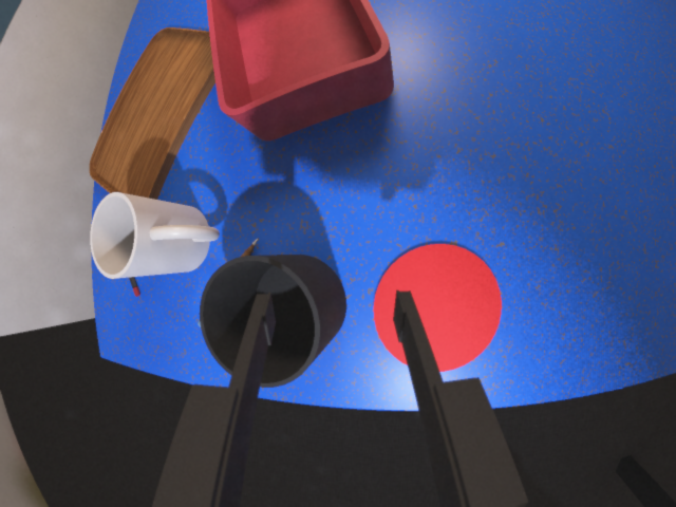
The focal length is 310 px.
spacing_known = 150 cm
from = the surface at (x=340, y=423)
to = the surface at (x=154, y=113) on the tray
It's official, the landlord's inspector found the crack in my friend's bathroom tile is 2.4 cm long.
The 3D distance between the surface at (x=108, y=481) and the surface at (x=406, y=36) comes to 387.6 cm.
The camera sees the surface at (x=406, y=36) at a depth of 32 cm.
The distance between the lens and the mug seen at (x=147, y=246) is 26.8 cm.
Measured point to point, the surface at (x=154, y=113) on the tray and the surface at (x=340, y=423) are 150 cm apart.
